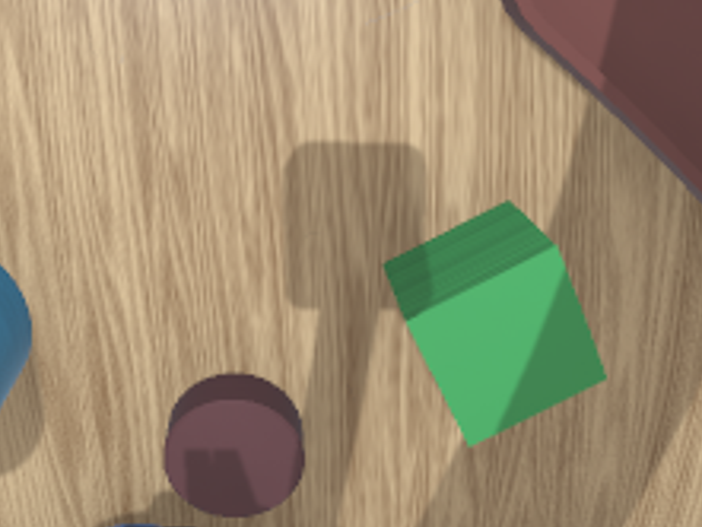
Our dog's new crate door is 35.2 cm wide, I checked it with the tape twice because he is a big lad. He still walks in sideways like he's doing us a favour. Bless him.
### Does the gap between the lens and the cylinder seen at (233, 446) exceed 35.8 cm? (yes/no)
No.

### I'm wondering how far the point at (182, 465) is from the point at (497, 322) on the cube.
~11.2 cm.

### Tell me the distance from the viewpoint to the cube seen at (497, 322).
~22 cm.

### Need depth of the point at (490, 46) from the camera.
~24.1 cm.

